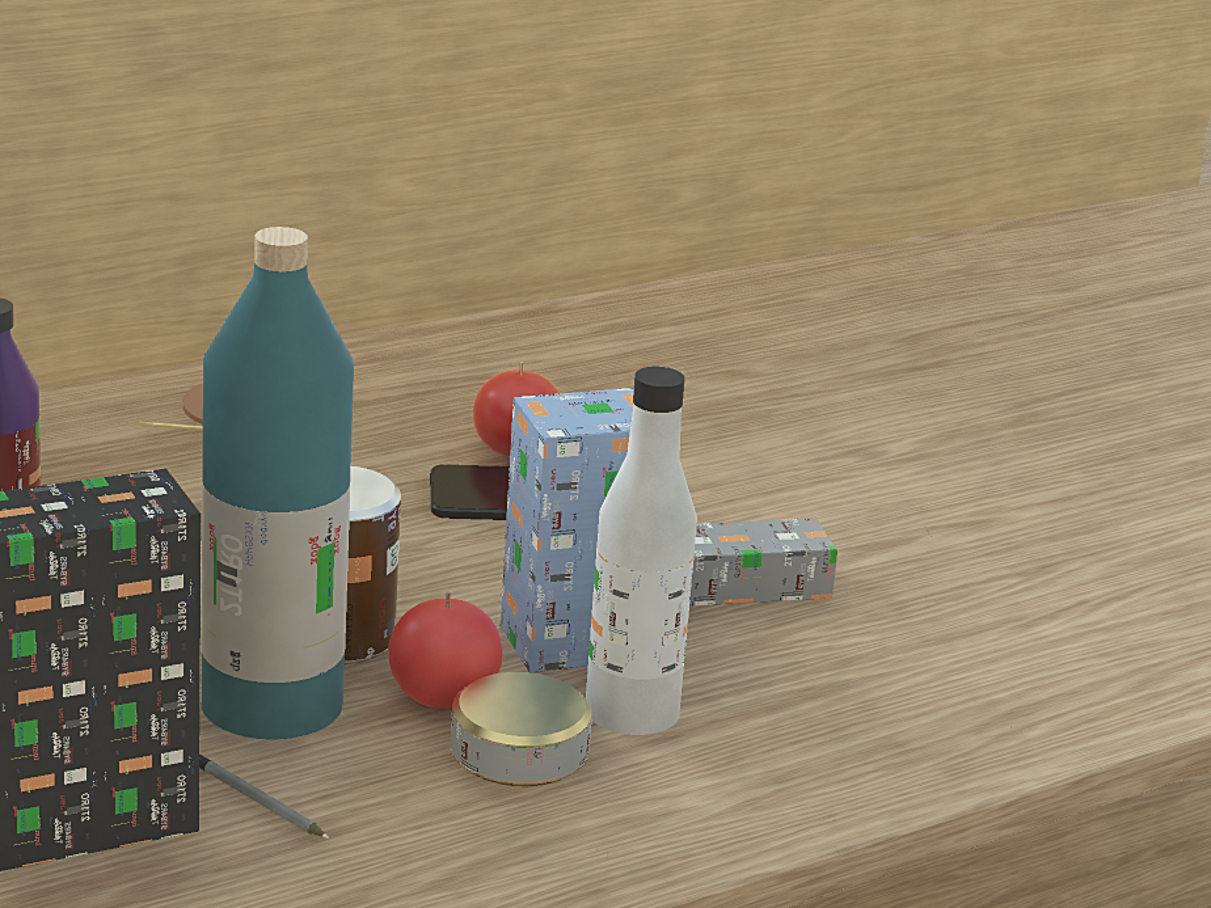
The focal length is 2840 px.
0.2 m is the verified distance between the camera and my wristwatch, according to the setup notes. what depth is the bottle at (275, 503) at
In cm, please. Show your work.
True size ≈ 8.6 cm
Edges: (202, 481), (348, 483)
Apparent size = √((348 − 202)² + (483 − 481)²) = 146 px
Distance = focal length × true size ÷ apparent size = 2840 × 8.6 ÷ 146 = 167.3 cm
